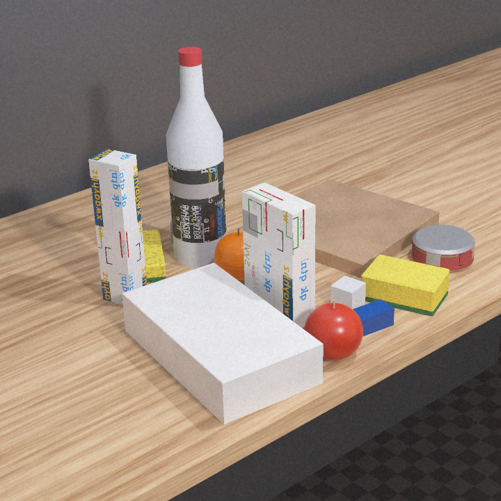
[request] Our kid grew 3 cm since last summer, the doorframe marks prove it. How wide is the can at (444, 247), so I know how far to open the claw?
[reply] 8 cm.
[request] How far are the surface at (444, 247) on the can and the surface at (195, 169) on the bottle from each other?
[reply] 35 cm.
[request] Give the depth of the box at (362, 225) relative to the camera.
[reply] 153 cm.
